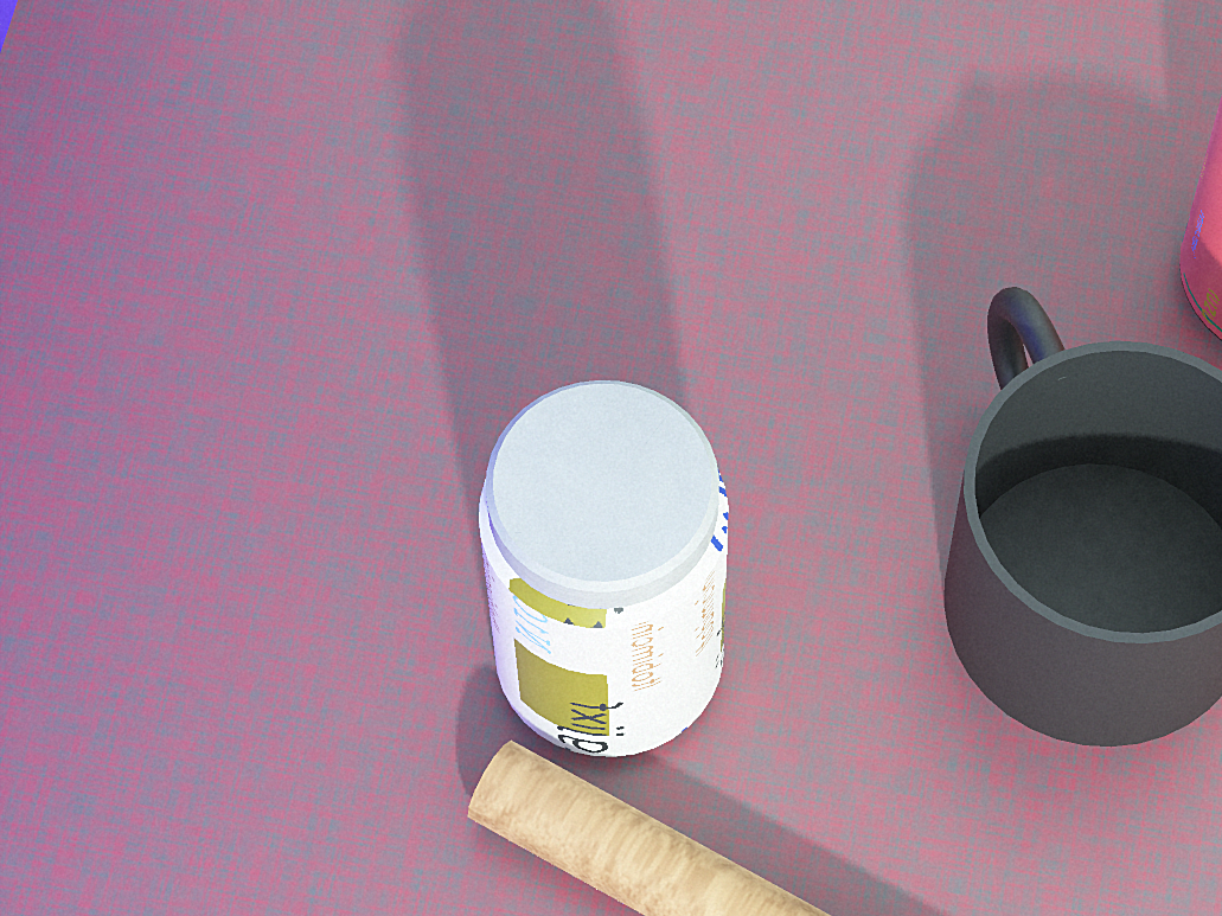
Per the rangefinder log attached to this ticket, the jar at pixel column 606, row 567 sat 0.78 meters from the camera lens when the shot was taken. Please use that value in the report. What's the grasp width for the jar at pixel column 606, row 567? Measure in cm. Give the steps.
Distance from the camera = 78.0 cm (as stated)
Edge pixels: (485, 568), (725, 568)
Size in the image = 725 - 485 = 240 px
Focal length ≈ 3540 px
True size = distance from the camera · size in the image / focal length = 78.0 · 240 / 3540 = 5.3 cm
